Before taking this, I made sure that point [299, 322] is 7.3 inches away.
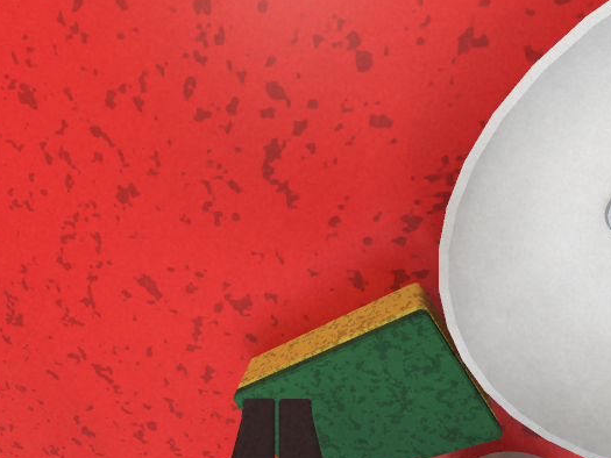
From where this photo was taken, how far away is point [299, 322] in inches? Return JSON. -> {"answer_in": 7.3}
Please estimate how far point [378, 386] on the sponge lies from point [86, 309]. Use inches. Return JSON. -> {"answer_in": 6.4}
